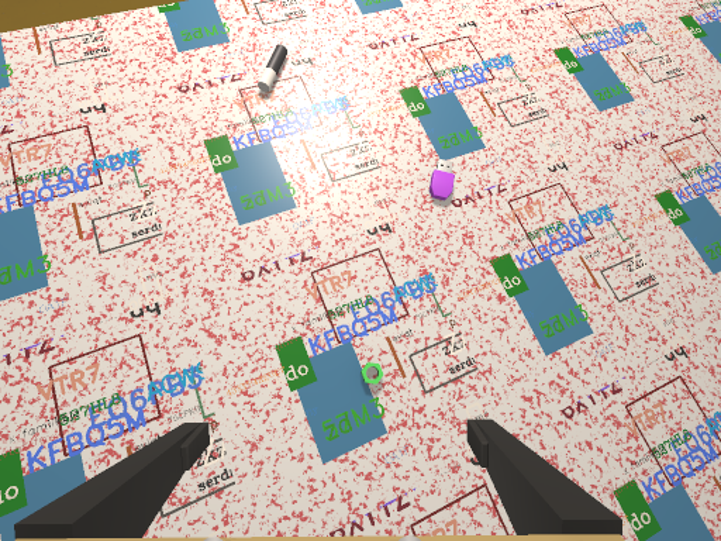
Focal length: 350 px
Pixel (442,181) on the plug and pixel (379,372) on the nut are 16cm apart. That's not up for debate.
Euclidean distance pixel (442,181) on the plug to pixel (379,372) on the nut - 16cm
